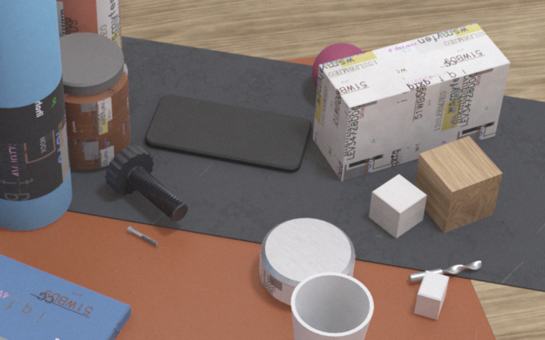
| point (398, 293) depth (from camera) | 130 cm. |
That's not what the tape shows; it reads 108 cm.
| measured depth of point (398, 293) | 108 cm. |
